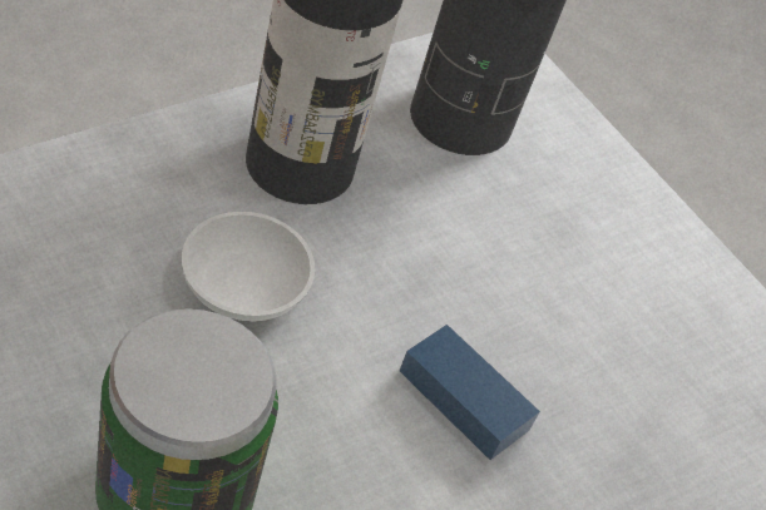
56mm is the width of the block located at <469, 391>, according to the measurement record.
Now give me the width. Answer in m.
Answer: 0.056
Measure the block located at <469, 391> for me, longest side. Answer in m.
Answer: 0.111
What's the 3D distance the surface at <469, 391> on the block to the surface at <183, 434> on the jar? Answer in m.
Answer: 0.309
